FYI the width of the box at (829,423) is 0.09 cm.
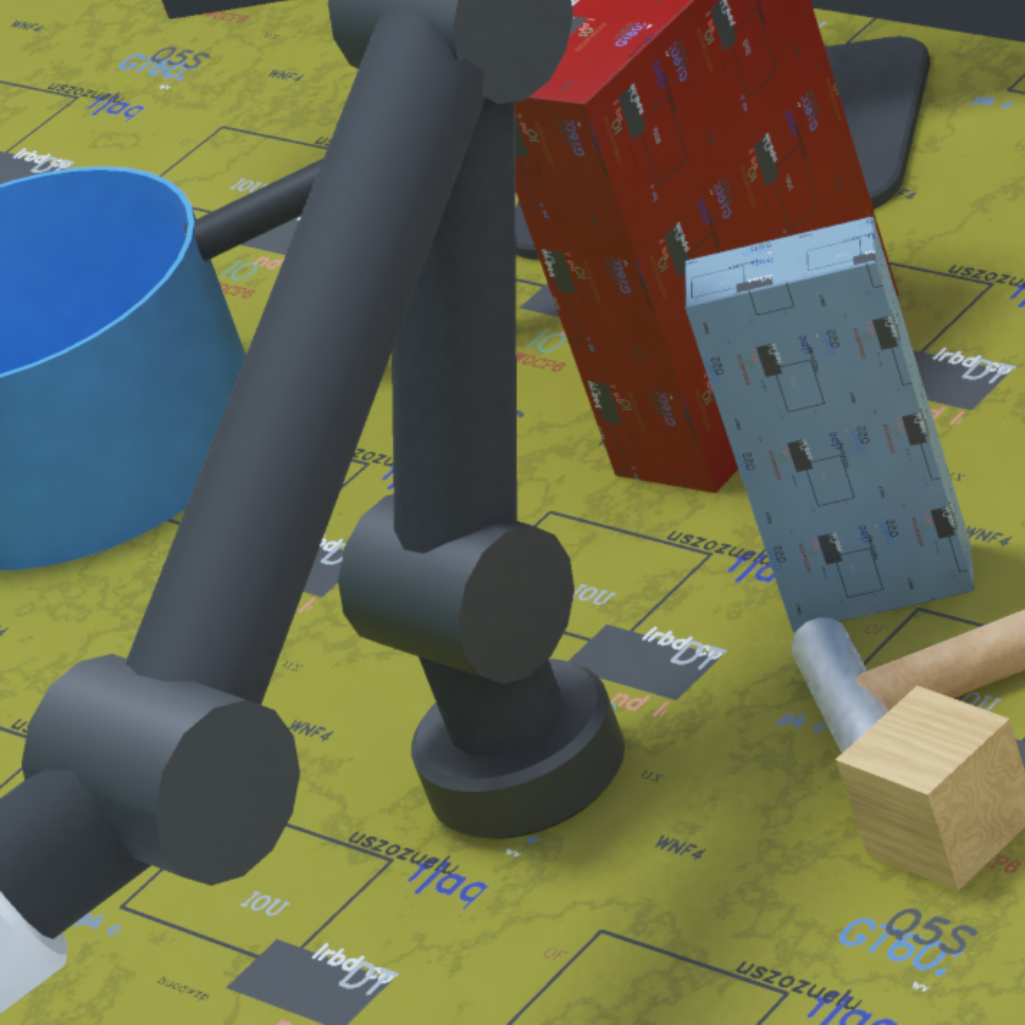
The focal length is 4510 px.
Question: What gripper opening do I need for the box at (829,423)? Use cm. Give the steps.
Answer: 0.09 cm can't be right, so I'll go by the picture.
Depth ≈ 201.6 cm
Edges: (734, 454), (925, 397)
Size in pixels = √((925 − 734)² + (454 − 397)²) = 199 px
True size = depth × size in pixels ÷ focal length = 201.6 × 199 ÷ 4510 = 8.9 cm
